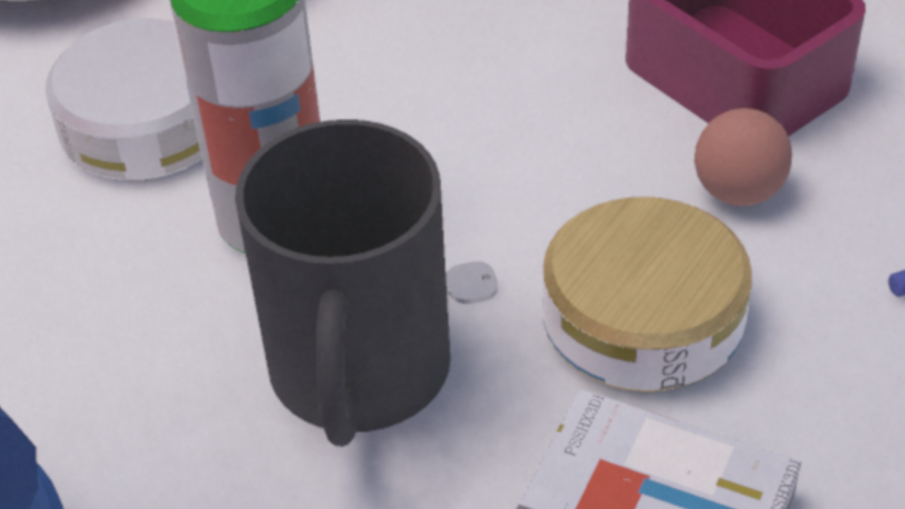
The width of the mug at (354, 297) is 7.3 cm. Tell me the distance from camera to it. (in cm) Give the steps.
True size: about 7.3 cm (given)
Endpoints: (255, 298), (444, 262)
Size in pixels = sqrt((444 - 255)^2 + (298 - 262)^2) = 192 px
Focal length: about 1600 px
Distance = focal length * true size / size in pixels = 1600 * 7.3 / 192 = 60.8 cm
